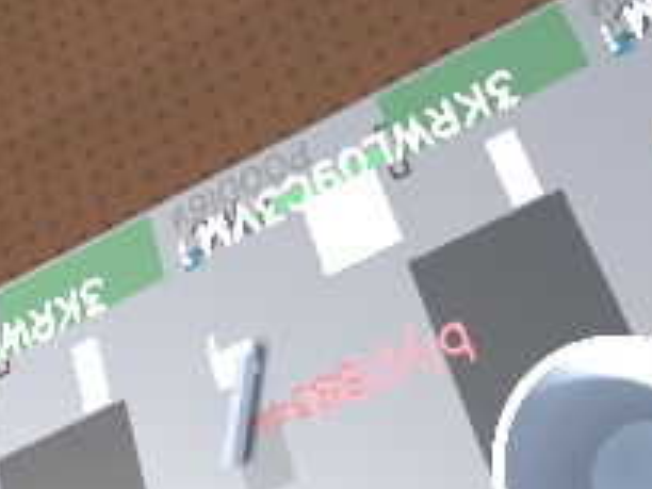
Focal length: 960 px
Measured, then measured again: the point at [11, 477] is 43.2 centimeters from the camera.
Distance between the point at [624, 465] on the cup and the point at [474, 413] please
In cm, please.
5.8

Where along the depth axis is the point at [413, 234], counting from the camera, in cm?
38.8

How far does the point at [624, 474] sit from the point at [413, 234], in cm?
12.2

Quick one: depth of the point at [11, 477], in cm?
43.2

